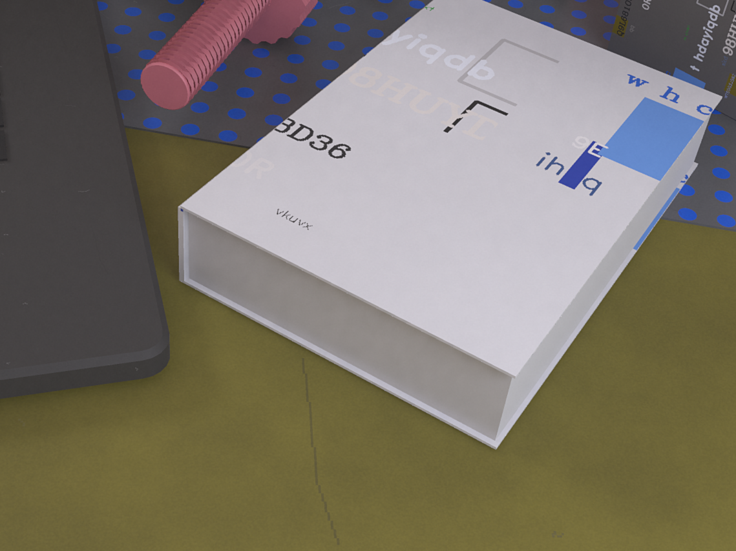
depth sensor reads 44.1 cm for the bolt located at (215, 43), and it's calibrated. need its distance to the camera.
44.1 cm.
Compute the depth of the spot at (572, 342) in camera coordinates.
39 cm.
